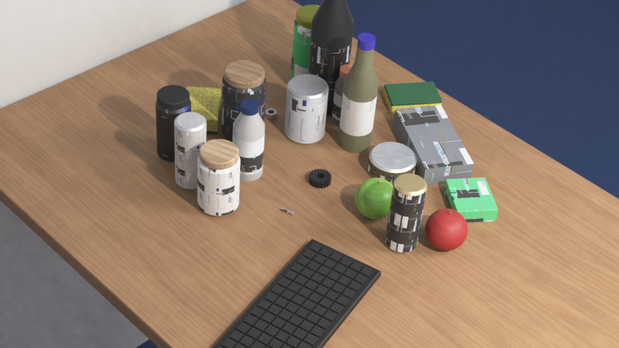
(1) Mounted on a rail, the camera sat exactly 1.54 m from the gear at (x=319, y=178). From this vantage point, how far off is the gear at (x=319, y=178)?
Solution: 1.54 m.
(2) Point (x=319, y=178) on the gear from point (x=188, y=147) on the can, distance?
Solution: Around 0.19 m.
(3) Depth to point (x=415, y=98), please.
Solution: Around 1.68 m.
